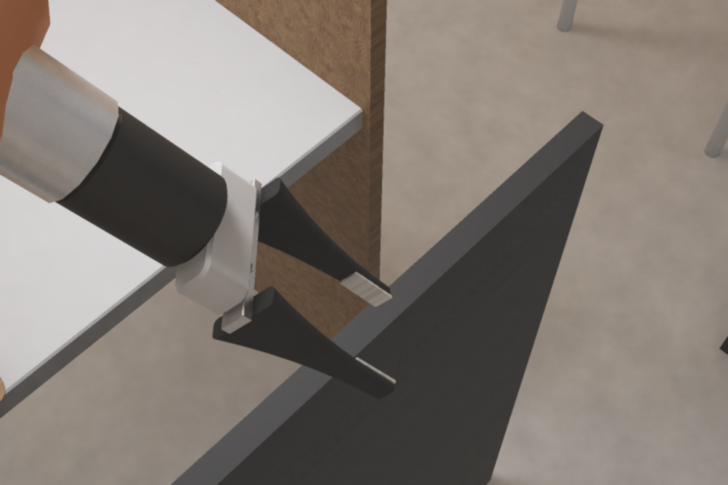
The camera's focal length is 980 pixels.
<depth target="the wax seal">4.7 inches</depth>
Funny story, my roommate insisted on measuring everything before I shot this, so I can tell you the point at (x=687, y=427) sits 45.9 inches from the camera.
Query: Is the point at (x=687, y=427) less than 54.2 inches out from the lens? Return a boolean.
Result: True
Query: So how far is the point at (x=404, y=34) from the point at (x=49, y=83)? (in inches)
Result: 48.8 inches
